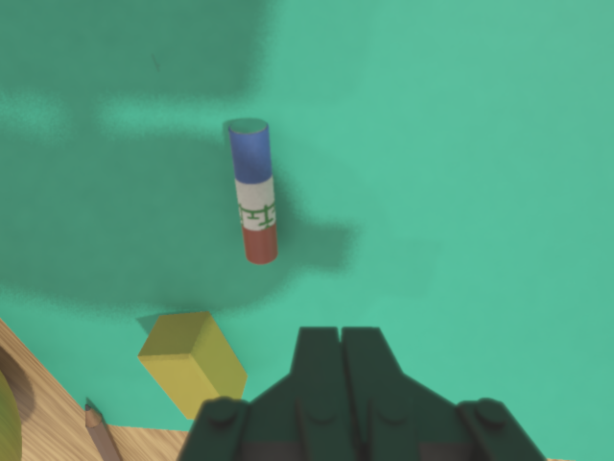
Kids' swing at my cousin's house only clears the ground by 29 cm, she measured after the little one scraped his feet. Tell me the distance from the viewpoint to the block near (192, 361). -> around 14.7 cm
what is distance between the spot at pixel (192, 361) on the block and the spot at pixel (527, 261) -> around 11.5 cm
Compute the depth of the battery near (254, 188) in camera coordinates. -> around 11.2 cm
